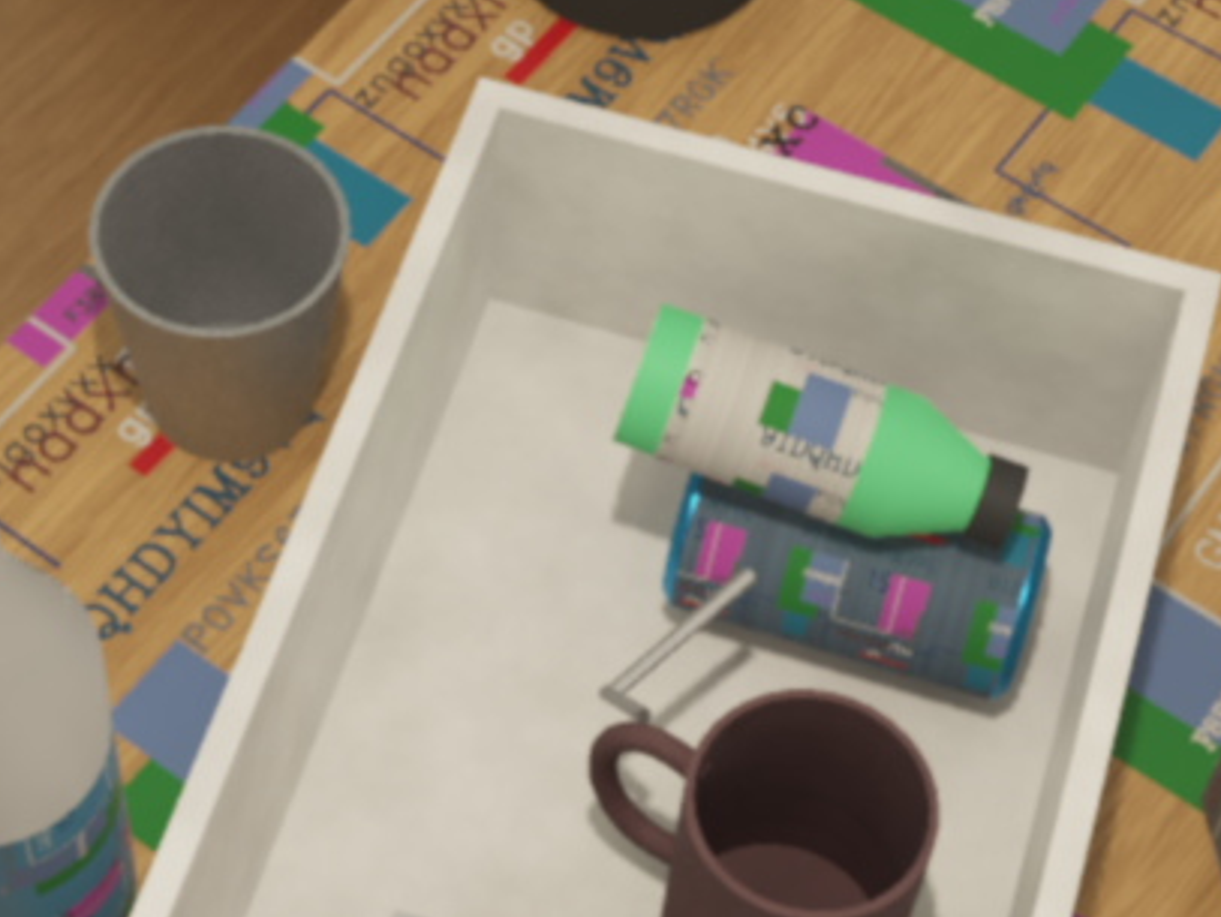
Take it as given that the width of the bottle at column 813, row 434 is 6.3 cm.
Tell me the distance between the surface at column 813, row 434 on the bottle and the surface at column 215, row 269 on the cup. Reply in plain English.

The 3D distance between the surface at column 813, row 434 on the bottle and the surface at column 215, row 269 on the cup comes to 33 cm.

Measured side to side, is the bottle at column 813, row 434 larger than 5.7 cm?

Yes.

